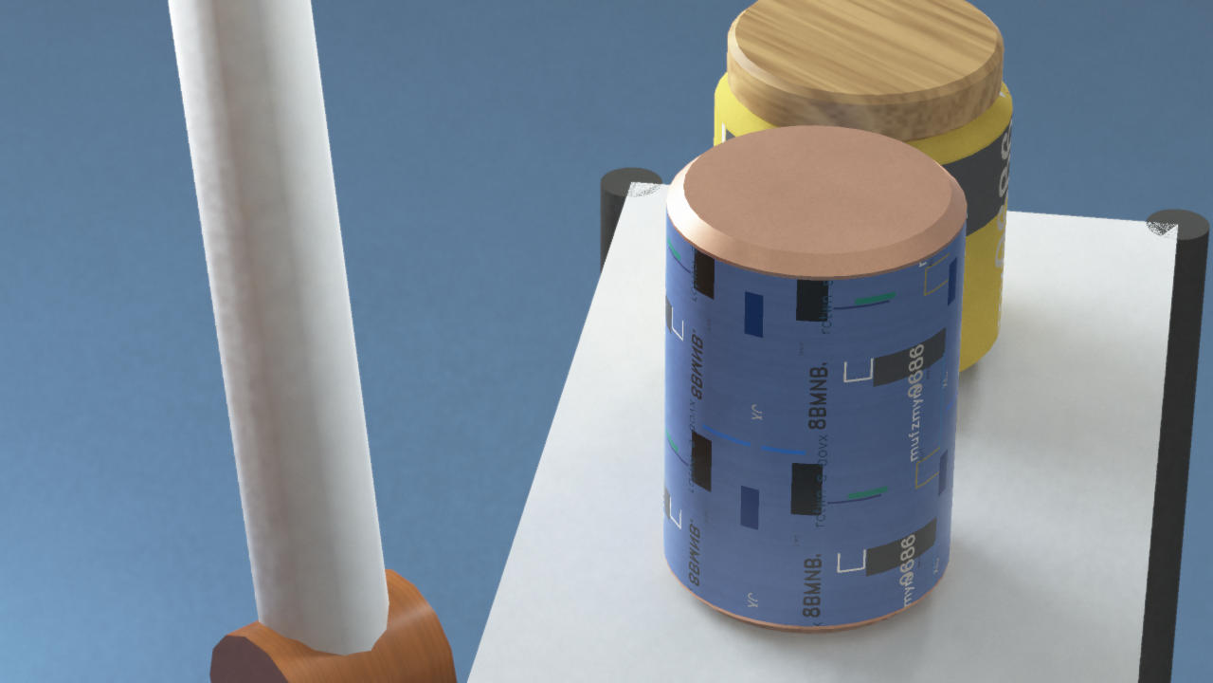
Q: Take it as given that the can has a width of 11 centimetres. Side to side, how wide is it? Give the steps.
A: Physical span ≈ 11.0 cm, as given
There's nothing to calculate: the width is 11.0 cm.
